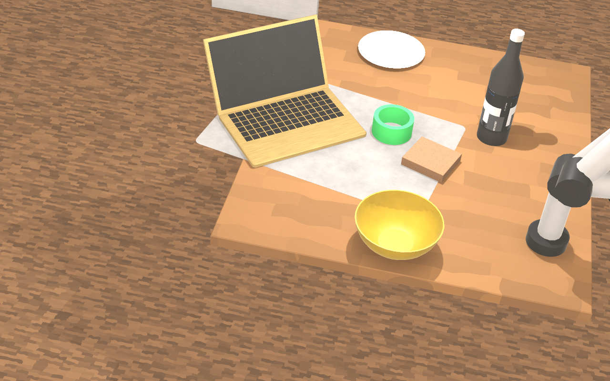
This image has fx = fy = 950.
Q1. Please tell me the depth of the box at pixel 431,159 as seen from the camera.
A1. 2.23 m

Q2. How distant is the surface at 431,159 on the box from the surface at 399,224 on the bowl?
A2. 0.23 m

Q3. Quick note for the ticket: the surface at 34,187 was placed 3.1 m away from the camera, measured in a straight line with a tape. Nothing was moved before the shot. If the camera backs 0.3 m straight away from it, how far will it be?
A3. 3.4 m

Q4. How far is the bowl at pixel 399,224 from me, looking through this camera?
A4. 2.12 m

